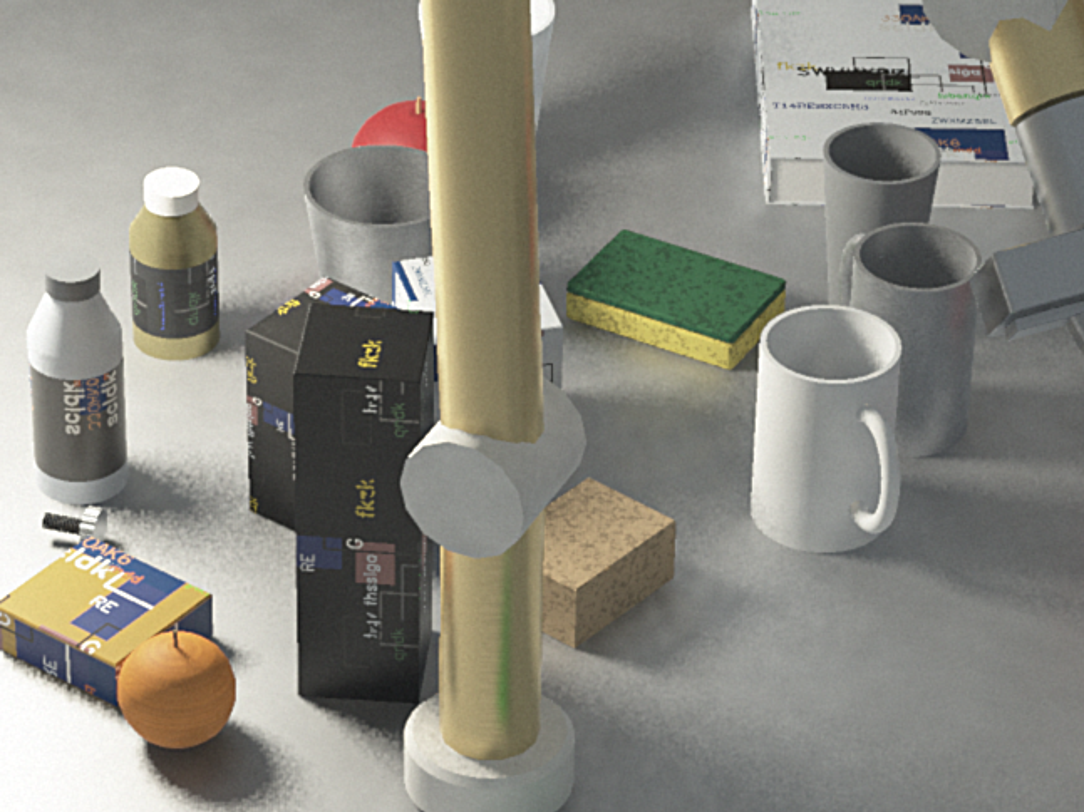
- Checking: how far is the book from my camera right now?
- Estimated at 2.84m.
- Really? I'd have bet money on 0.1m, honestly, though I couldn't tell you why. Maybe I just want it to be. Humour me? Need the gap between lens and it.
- Roughly 2.84m from the viewpoint.
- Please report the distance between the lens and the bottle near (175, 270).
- Depth: 2.59m.
